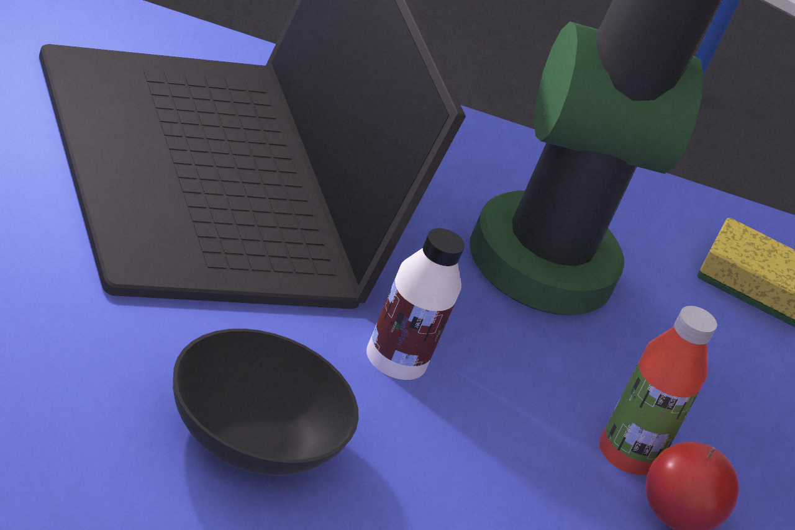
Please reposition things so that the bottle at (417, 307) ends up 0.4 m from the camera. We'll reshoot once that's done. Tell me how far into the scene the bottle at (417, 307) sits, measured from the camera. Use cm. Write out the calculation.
Physical span ~ 13.1 cm
Opposite edges: (388, 375), (450, 230)
Apparent span = sqrt((450 - 388)**2 + (375 - 230)**2) = 158 px
Focal length ~ 2340 px
Distance = focal length * physical span / apparent span = 2340 * 13.1 / 158 = 194.0 cm
